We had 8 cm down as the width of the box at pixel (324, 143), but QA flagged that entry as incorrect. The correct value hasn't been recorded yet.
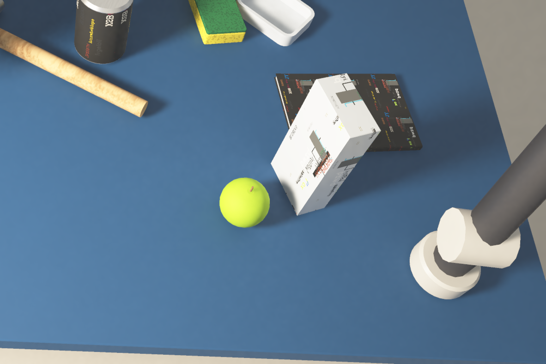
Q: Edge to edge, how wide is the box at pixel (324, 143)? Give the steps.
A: Depth ≈ 85.4 cm
Endpoints: (292, 123), (353, 167)
Span in pixels = sqrt((353 - 292)^2 + (167 - 123)^2) = 75 px
Focal length ≈ 680 px
Actual span = depth * span in pixels / focal length = 85.4 * 75 / 680 = 9.4 cm
